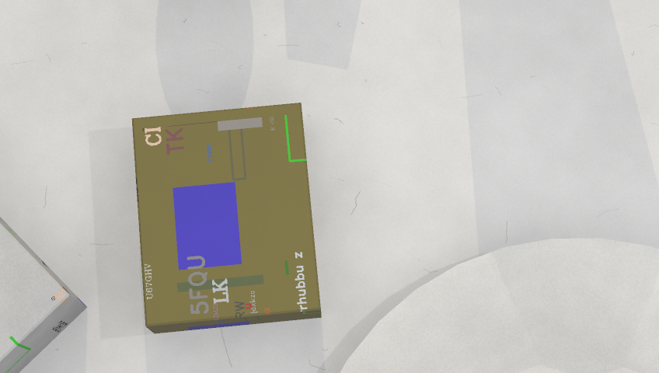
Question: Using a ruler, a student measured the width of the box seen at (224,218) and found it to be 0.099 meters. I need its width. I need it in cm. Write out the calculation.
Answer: Physical span ≈ 9.9 cm (as stated)
So the width is 9.9 cm.
